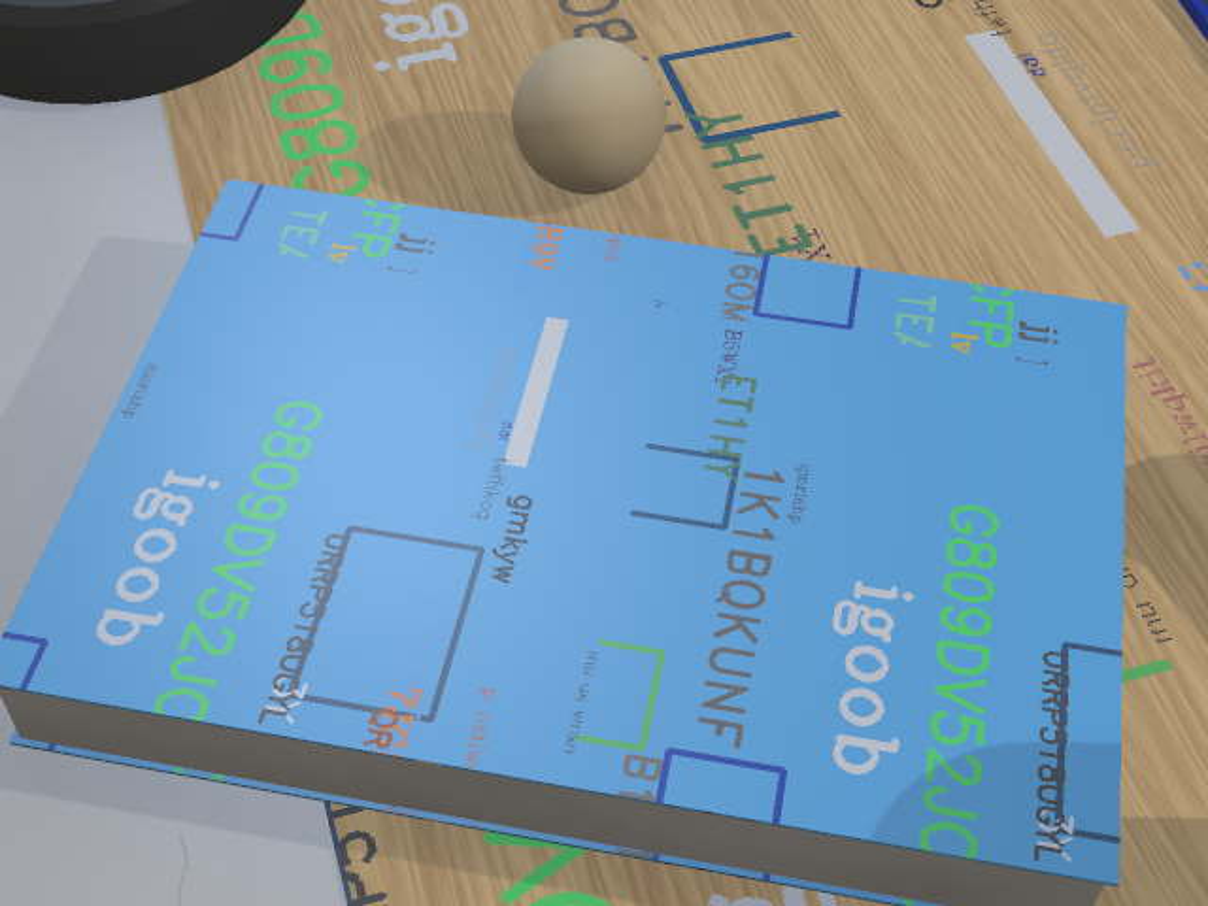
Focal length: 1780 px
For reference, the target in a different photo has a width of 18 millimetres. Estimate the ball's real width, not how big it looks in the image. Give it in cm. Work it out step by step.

Distance from the camera ≈ 48.3 cm
Endpoints: (512, 116), (665, 116)
Size in pixels = 665 − 512 = 153 px
Actual size = distance from the camera × size in pixels ÷ focal length = 48.3 × 153 ÷ 1780 = 4.2 cm
